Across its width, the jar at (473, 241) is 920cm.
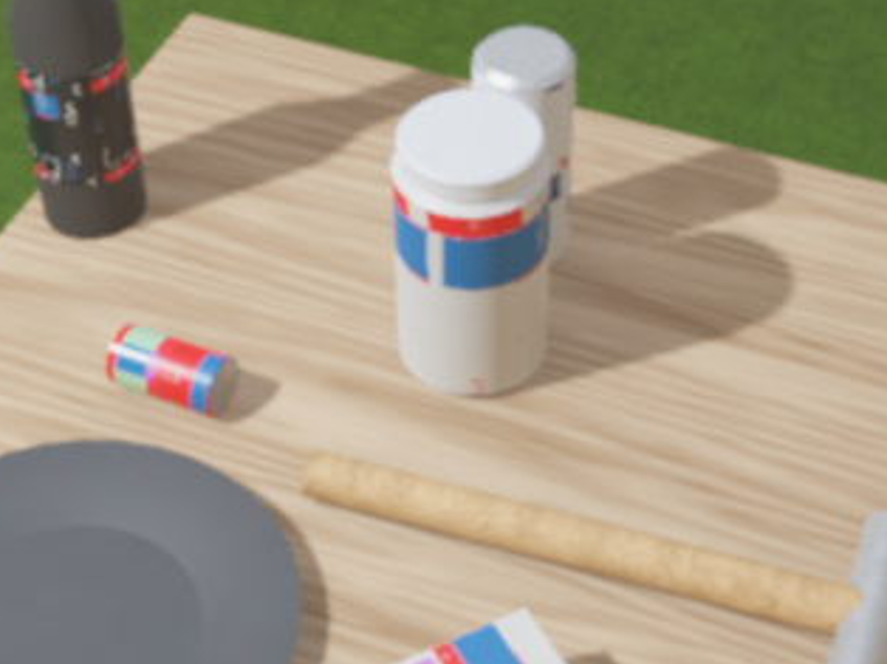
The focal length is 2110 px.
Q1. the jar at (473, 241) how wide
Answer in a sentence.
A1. About 7.4cm, going by the photo. Is 920cm a typo?

